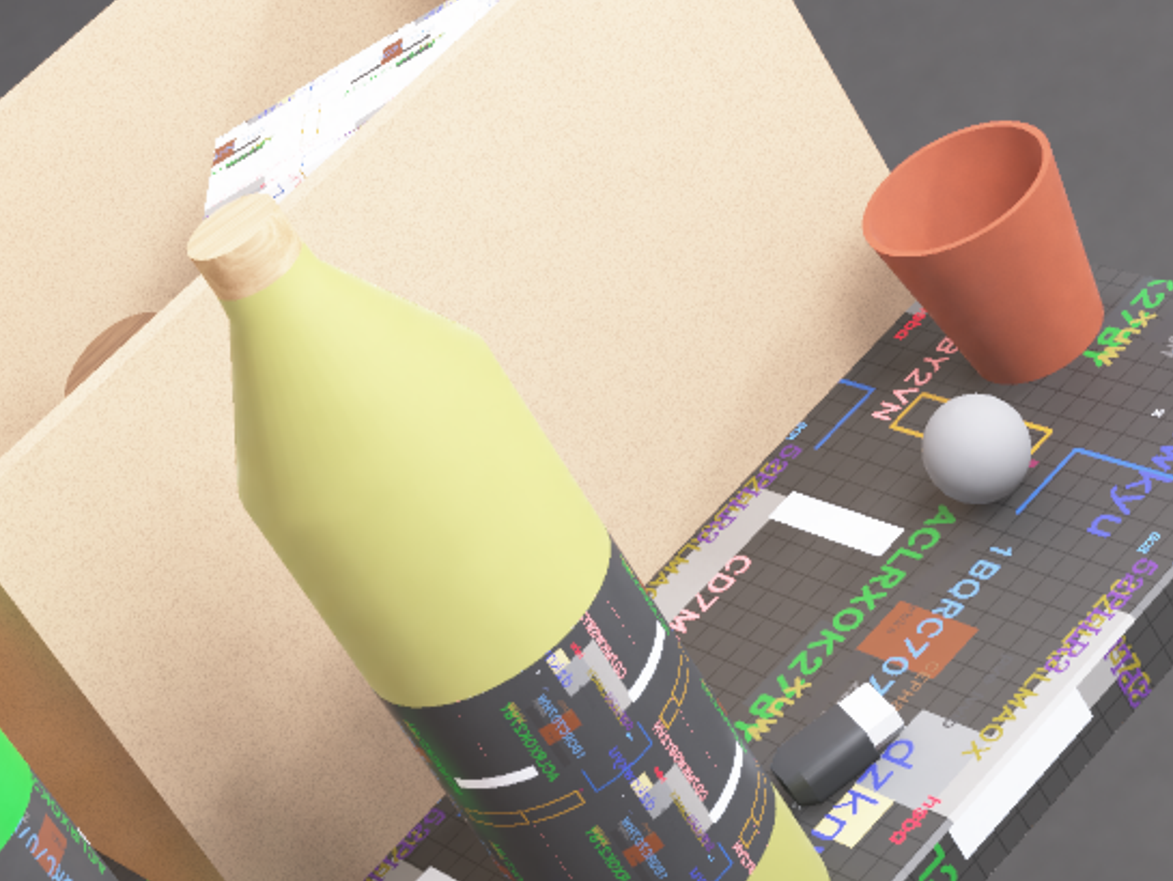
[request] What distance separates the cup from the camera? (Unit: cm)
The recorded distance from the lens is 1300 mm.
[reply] 130 cm
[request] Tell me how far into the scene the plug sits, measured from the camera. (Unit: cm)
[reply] 118.6 cm
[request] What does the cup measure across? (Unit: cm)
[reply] 6.8 cm
